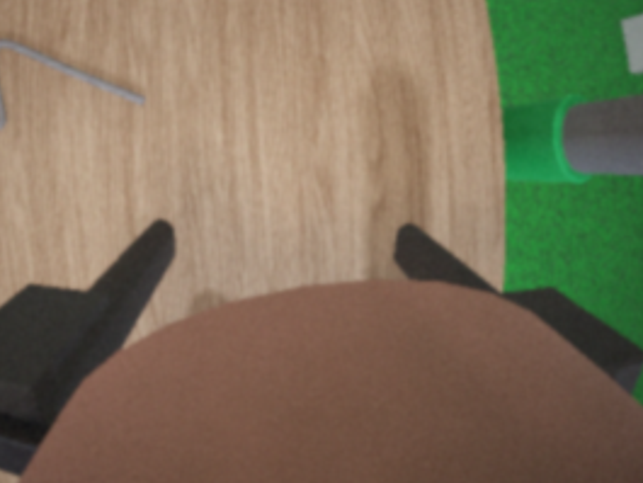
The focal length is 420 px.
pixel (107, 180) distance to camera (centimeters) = 26.6
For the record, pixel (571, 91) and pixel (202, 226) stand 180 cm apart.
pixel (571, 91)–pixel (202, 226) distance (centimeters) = 180
